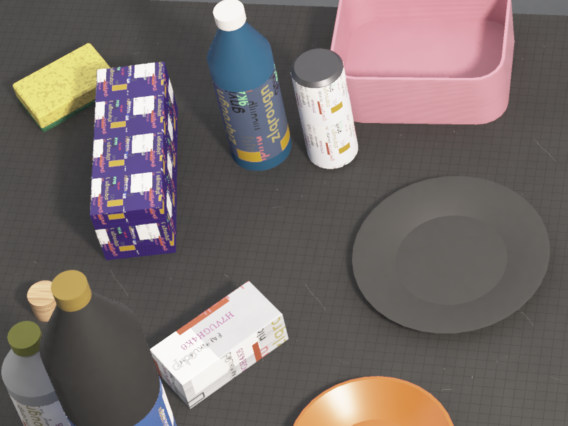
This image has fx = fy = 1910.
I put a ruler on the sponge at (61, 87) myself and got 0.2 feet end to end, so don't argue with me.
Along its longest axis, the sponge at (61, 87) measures 0.2 feet.
